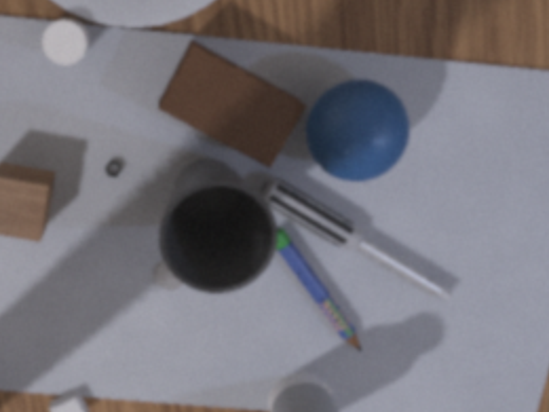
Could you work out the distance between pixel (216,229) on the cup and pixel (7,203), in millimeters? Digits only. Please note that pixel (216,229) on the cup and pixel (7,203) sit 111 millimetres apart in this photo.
111
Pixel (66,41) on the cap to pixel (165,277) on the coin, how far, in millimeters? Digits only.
142
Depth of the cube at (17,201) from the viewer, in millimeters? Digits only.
385
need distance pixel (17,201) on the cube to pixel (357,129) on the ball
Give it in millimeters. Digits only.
171
